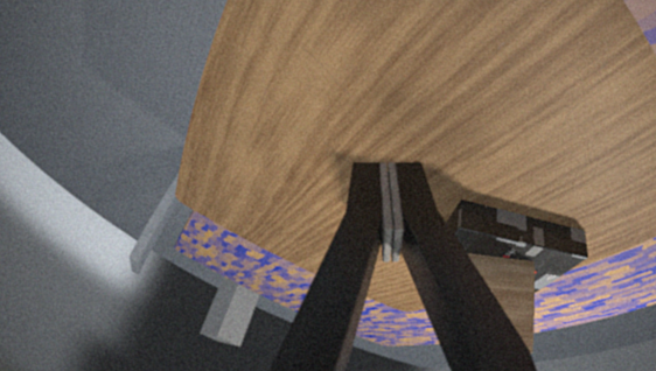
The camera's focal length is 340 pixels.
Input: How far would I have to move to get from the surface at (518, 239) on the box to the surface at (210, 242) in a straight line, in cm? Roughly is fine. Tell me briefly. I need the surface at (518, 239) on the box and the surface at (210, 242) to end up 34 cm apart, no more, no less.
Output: approx 44 cm
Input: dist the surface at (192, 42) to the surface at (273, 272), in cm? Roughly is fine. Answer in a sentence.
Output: The distance is about 98 cm.
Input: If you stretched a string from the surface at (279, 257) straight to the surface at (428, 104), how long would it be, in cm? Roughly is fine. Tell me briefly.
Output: approx 34 cm
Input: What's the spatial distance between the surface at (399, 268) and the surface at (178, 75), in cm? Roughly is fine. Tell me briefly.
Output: Just about 128 cm.
